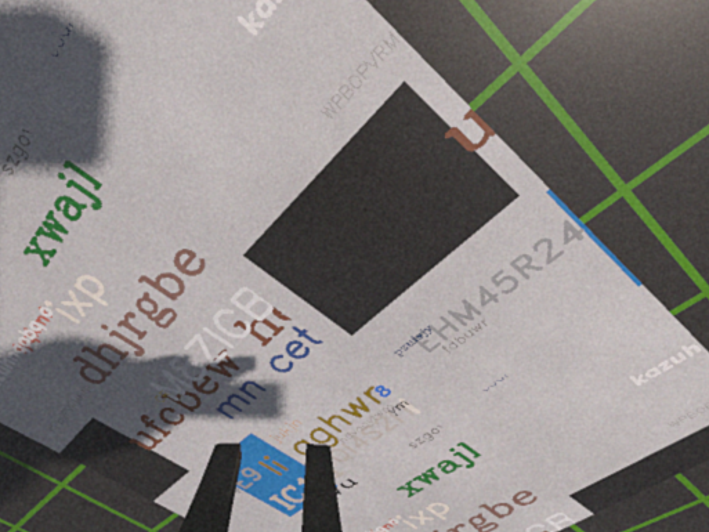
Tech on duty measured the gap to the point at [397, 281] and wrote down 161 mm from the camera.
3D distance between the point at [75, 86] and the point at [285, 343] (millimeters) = 105
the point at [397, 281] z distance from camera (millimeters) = 161
